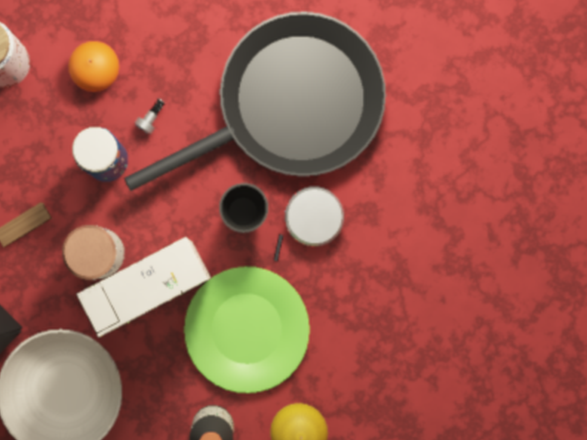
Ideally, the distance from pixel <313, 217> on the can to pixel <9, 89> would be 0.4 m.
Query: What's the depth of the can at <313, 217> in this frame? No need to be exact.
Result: 1.5 m
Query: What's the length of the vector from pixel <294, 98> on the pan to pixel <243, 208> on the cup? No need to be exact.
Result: 0.2 m
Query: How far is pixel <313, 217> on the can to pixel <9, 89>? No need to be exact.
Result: 0.5 m
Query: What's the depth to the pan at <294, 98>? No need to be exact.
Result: 1.5 m
